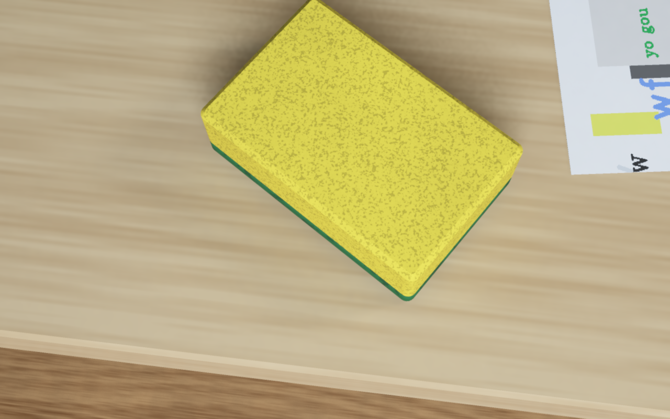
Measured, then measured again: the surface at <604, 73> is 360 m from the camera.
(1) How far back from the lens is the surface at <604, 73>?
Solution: About 360 millimeters, going by the photo. Is 360 m a typo?
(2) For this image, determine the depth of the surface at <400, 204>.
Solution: It's roughly 311 millimeters from the lens.
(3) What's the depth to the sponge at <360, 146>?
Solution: It's roughly 318 millimeters from the lens.
